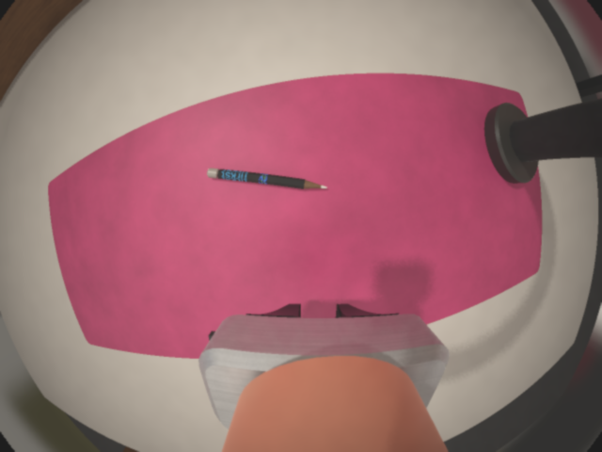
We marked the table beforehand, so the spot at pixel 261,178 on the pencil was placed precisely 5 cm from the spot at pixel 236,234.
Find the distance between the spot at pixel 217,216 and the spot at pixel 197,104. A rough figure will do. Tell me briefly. I get 10 cm.
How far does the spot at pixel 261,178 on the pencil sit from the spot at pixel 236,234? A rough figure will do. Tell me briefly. Straight line: 5 cm.
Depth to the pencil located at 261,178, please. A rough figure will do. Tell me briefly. 17 cm from the camera.
